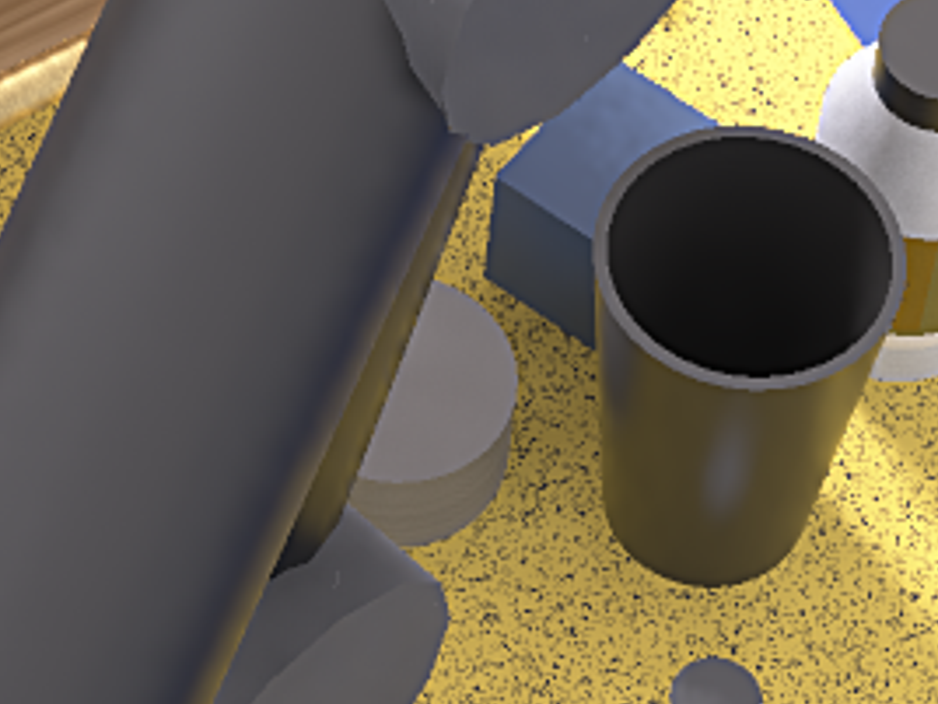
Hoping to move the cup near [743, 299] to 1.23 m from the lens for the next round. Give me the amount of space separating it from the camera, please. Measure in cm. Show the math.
Real size ~ 6.2 cm
Opposite edges: (596, 357), (876, 357)
Size in the image = 876 - 596 = 280 px
Focal length ~ 6060 px
Depth = focal length * real size / size in the image = 6060 * 6.2 / 280 = 134.2 cm
